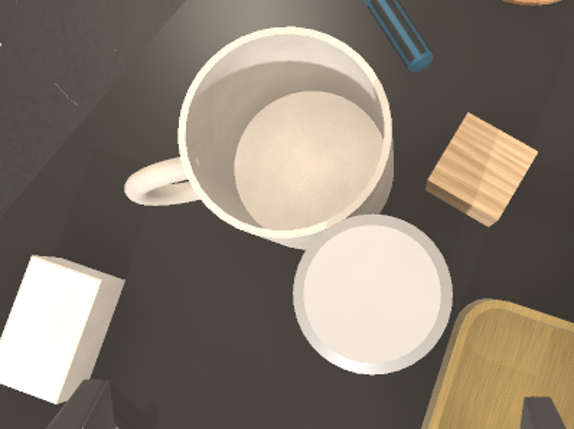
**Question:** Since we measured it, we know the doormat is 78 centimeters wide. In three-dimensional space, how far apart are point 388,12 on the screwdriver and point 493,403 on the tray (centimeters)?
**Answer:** About 20 centimeters.

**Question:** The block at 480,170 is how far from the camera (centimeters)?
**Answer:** About 33 centimeters.

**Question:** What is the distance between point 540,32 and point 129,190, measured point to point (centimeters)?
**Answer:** About 22 centimeters.

